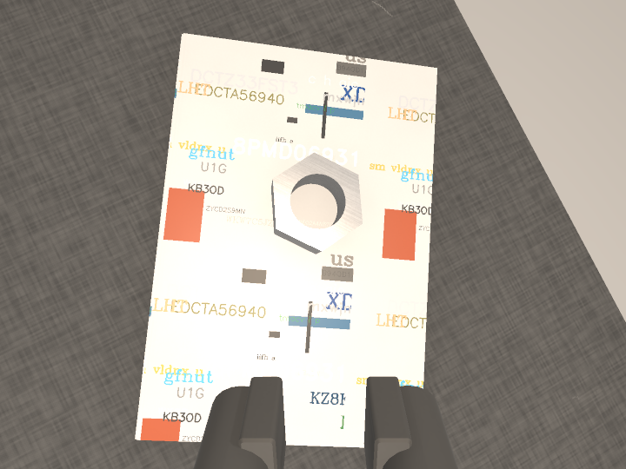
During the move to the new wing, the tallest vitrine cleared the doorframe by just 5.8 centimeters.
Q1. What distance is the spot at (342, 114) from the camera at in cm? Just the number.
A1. 22.8

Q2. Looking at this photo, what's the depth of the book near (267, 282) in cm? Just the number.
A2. 21.4

